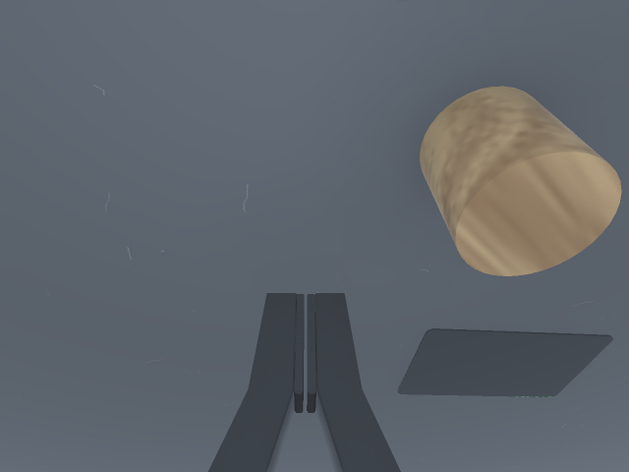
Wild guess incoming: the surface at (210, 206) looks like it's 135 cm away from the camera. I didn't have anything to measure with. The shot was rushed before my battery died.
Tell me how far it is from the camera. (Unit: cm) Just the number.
12.3
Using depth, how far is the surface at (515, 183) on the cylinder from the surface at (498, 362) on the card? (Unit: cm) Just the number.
13.4
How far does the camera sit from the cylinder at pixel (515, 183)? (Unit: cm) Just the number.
8.1
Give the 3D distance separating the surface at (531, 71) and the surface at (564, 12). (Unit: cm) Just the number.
1.3
